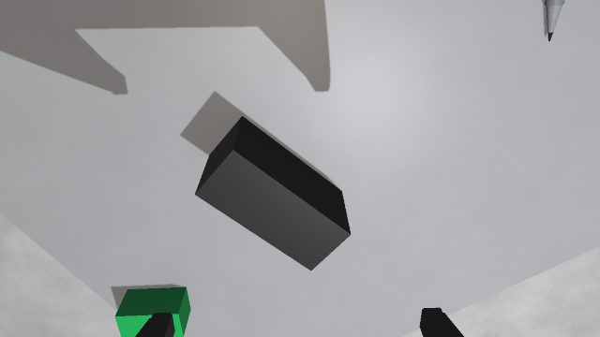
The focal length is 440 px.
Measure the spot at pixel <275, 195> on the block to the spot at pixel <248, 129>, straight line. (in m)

0.046 m

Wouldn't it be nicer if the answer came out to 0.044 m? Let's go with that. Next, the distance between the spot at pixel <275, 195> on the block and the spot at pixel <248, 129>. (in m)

0.046 m

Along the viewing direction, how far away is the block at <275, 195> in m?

0.239 m

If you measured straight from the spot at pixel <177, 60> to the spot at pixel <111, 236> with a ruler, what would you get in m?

0.138 m

